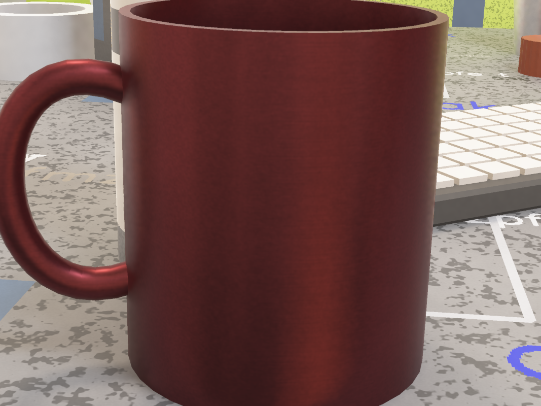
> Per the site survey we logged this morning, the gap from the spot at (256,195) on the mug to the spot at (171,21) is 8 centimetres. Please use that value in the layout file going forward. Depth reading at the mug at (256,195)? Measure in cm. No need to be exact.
22
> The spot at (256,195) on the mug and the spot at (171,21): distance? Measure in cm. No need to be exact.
8
